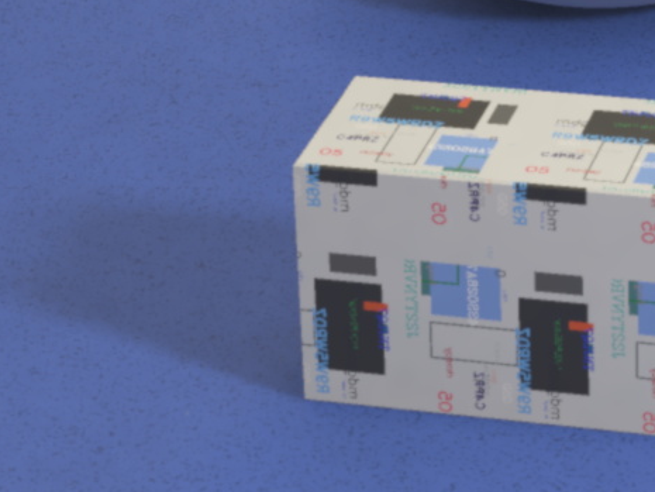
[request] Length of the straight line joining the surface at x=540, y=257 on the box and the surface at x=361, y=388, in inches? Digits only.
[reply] 2.8
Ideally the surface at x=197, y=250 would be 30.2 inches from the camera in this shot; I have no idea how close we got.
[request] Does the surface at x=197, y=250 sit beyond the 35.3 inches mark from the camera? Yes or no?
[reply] yes
